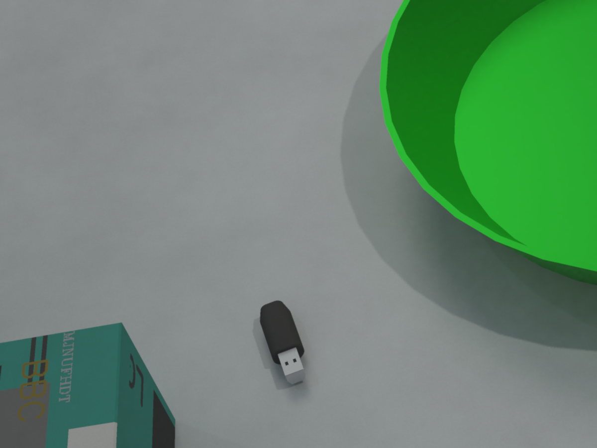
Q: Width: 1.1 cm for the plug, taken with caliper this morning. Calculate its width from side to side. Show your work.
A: Physical size = 1.1 cm, as given
Answer: 1.1 cm
